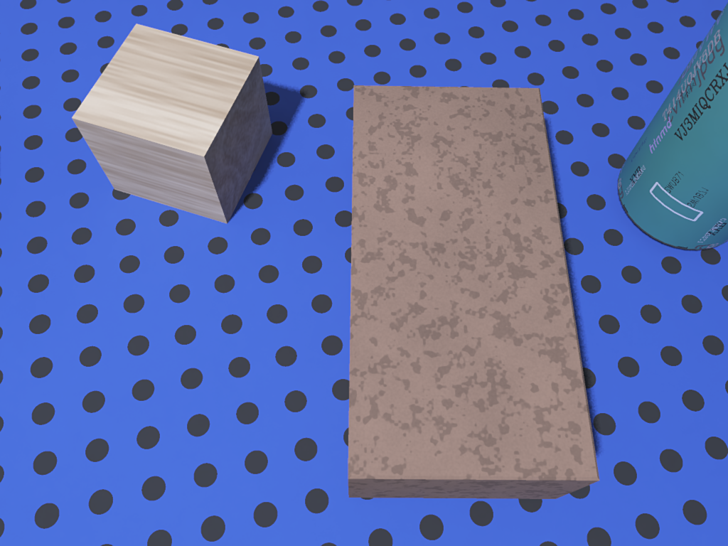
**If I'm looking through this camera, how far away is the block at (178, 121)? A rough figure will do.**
Around 23 centimetres.

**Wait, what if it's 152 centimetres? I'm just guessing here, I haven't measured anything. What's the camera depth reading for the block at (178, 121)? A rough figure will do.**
About 23 centimetres.

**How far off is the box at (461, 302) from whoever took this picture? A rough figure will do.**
Roughly 20 centimetres.

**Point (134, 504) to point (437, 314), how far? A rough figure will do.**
About 12 centimetres.

